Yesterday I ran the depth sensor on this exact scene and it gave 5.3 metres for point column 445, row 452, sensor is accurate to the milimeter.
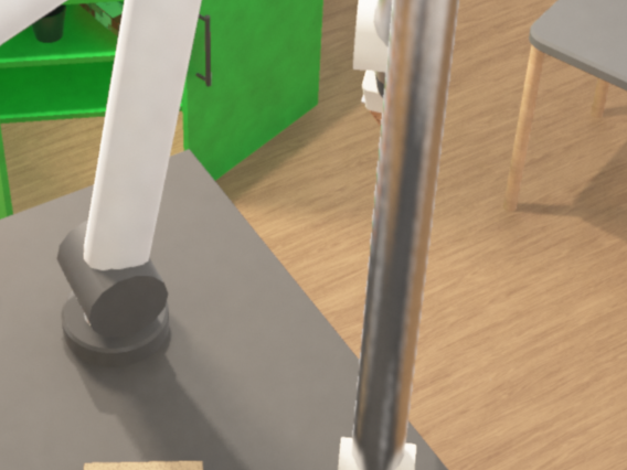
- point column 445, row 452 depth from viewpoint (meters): 5.3
